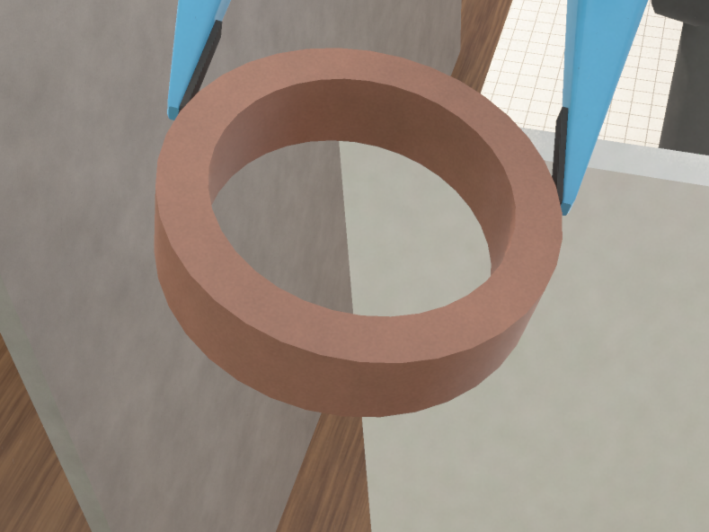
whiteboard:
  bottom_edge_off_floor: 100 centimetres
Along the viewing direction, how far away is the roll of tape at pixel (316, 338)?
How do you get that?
Physical size ≈ 9.5 cm
Edge pixels: (157, 168), (541, 296)
Size in pixels = sqrt((541 - 157)^2 + (296 - 168)^2) = 405 px
Focal length ≈ 1050 px
Depth = focal length * physical size / size in pixels = 1050 * 9.5 / 405 = 24.6 cm
